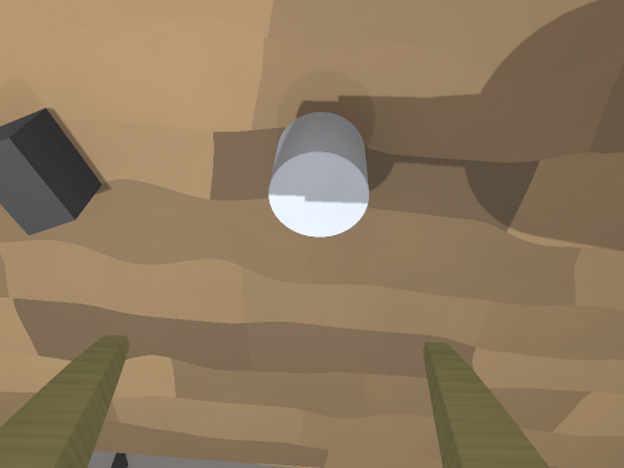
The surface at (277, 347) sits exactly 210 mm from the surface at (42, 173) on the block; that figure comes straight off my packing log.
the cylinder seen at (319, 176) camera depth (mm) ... 231
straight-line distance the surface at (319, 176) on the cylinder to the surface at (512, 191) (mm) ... 128
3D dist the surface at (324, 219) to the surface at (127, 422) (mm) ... 329
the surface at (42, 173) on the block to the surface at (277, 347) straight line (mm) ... 210
